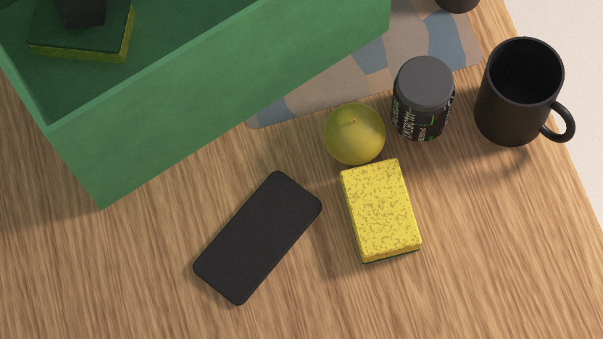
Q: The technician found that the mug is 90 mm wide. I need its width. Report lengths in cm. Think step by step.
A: Actual size ≈ 9.0 cm, as given
No estimate is needed, so the answer is 9.0 cm.
